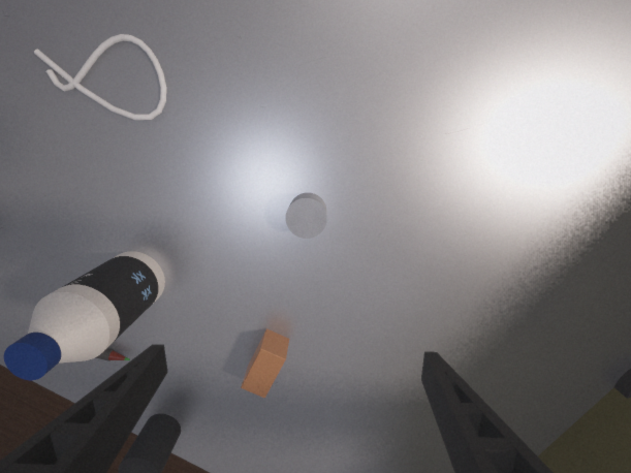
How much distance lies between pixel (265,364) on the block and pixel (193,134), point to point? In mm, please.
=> 239 mm
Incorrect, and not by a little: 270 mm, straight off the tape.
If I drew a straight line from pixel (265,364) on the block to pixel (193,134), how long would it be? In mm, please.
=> 270 mm, as you mentioned.
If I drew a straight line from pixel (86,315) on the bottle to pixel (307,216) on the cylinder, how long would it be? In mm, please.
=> Straight line: 219 mm.
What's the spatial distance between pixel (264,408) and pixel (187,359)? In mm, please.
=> I get 124 mm.
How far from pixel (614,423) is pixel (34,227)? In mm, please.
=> 737 mm
